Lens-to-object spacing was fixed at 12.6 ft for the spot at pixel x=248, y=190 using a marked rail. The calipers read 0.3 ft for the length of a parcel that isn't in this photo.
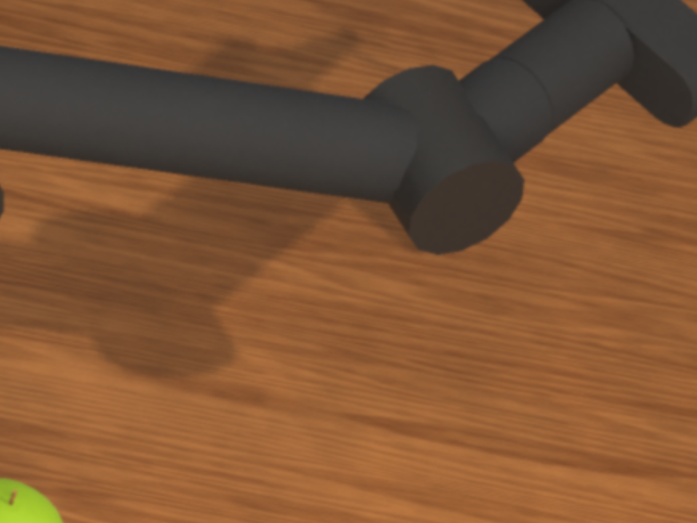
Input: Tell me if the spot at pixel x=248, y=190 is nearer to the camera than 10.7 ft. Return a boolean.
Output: false
